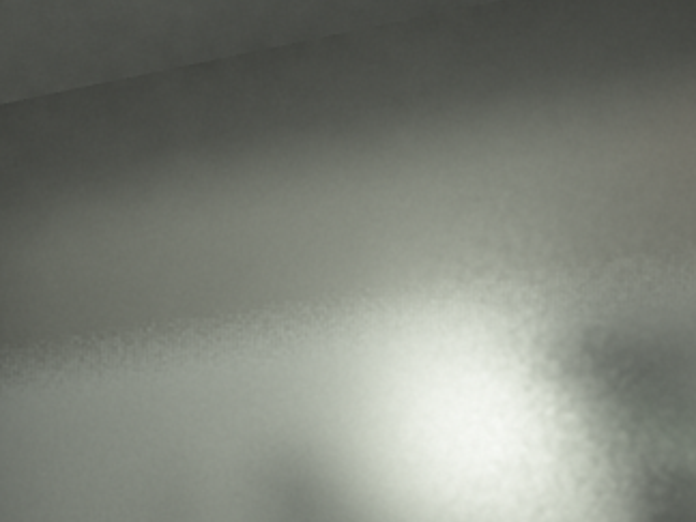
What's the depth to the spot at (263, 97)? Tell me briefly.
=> Close to 14.6 cm.
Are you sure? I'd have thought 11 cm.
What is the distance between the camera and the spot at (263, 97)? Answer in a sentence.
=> It's roughly 14.6 cm from the lens.
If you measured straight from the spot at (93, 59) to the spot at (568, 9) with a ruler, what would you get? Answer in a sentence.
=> They're about 5.7 cm apart.
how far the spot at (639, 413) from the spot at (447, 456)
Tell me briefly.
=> 2.2 cm
